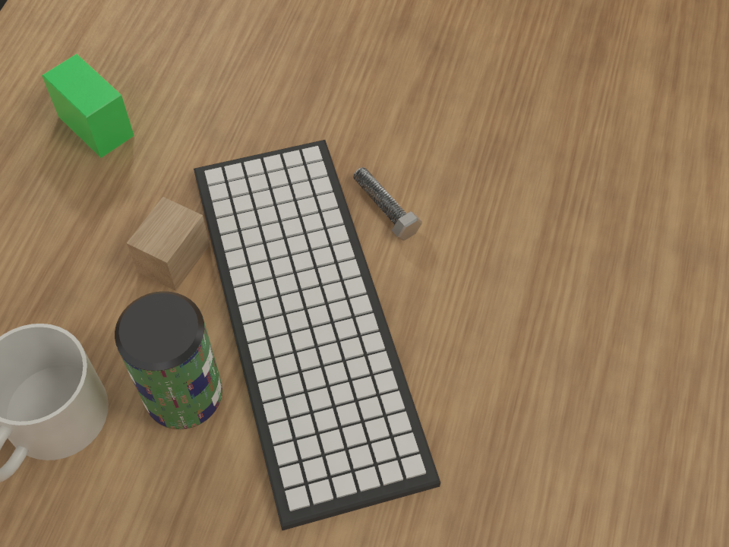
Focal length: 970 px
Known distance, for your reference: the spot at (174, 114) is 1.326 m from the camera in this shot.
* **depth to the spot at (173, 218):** 1.159 m.
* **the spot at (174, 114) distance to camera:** 1.326 m.
